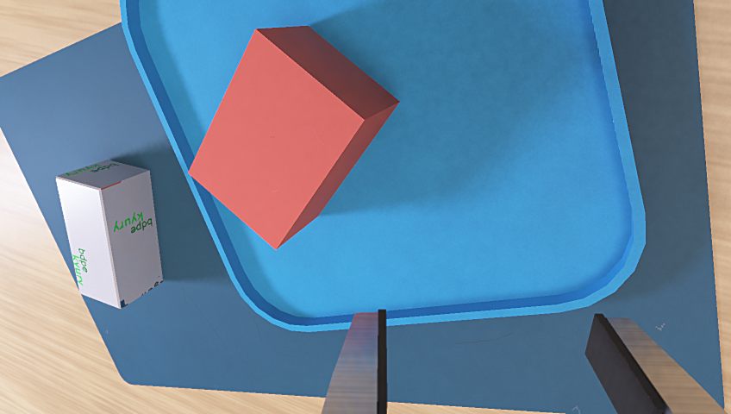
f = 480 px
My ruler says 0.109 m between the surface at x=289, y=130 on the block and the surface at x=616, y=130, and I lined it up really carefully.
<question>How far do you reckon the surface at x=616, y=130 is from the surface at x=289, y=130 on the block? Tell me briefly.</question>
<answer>I get 0.109 m.</answer>
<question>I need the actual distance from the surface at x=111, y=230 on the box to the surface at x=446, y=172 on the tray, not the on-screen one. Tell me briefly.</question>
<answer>I get 0.171 m.</answer>
